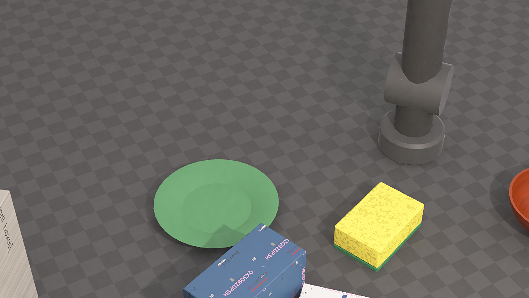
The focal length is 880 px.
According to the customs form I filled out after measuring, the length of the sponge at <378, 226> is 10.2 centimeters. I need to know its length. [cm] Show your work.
Real size ≈ 10.2 cm, as given
There's nothing to calculate: the length is 10.2 cm.
